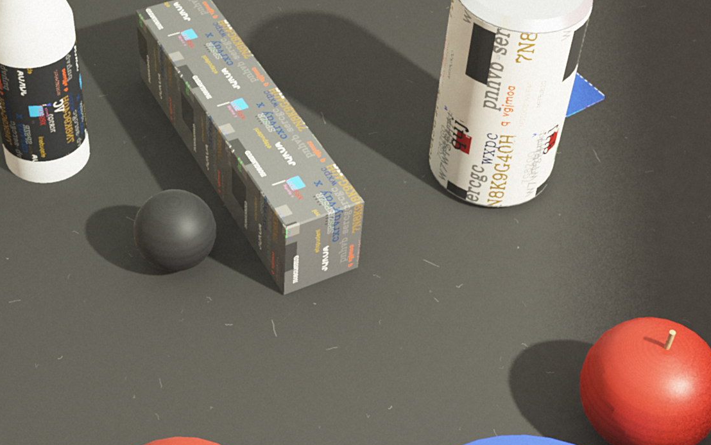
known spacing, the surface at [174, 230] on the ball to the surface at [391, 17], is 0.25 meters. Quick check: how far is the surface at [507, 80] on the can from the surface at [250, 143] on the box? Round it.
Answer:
around 0.13 meters
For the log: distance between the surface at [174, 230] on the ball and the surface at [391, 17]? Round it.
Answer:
0.25 meters
